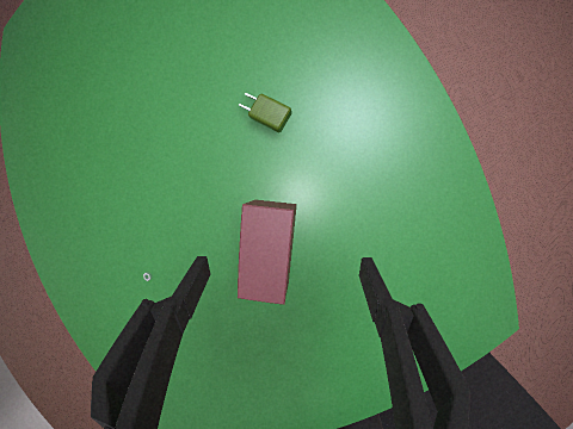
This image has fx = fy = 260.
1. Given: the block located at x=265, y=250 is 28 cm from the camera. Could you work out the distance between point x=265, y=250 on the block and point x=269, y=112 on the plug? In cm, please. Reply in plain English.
The 3D distance between point x=265, y=250 on the block and point x=269, y=112 on the plug comes to 16.8cm.
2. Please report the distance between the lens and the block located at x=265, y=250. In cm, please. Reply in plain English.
The scene depth at the block located at x=265, y=250 is 28cm.
